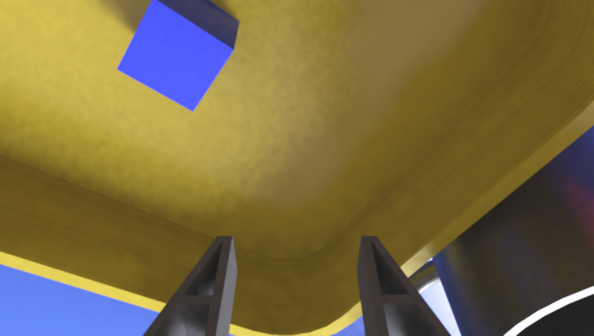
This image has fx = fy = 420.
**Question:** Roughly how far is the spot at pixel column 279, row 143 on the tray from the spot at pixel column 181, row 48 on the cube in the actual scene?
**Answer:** around 5.9 cm

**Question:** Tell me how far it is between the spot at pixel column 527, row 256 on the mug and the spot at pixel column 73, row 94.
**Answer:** around 15.5 cm

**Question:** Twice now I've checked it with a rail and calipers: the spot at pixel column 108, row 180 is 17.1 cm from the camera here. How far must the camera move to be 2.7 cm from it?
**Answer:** 14.4 cm

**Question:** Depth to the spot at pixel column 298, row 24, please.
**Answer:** around 13.6 cm

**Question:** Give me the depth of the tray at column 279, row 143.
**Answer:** around 16.3 cm

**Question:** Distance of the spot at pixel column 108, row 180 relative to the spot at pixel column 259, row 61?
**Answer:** around 8 cm

